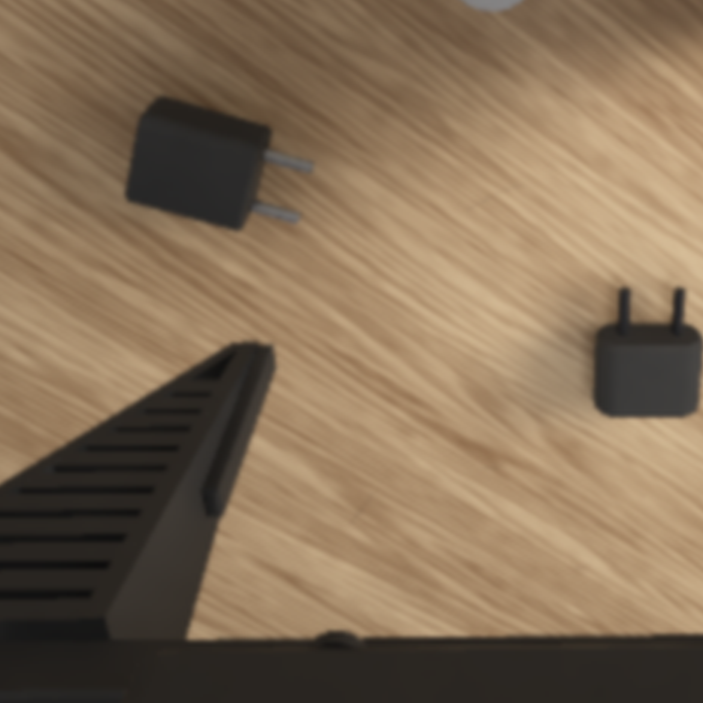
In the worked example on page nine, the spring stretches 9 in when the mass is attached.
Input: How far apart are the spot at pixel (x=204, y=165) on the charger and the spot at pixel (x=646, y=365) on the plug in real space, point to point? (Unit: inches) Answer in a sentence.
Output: Measured in 3D, the distance from the spot at pixel (x=204, y=165) on the charger to the spot at pixel (x=646, y=365) on the plug is 6.3 in.
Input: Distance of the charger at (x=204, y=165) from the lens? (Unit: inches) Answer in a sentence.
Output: In camera coordinates, the charger at (x=204, y=165) has a depth of 13.4 in.
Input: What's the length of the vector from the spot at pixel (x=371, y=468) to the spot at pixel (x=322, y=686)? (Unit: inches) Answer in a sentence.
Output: The distance from the spot at pixel (x=371, y=468) to the spot at pixel (x=322, y=686) is 13.3 in.
